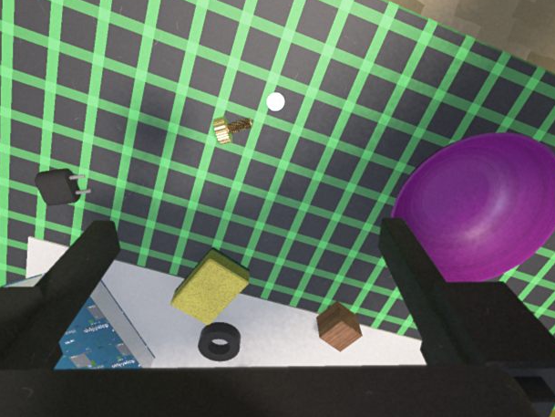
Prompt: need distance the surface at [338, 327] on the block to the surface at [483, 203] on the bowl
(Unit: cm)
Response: 24.1

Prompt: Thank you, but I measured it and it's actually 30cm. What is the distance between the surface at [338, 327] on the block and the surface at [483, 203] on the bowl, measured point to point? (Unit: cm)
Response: 30

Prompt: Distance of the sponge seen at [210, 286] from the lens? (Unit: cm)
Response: 58.8

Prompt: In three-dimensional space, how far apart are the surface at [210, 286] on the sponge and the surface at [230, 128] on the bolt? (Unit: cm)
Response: 25.8

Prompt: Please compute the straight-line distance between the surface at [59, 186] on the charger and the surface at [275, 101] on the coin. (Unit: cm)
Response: 32.4

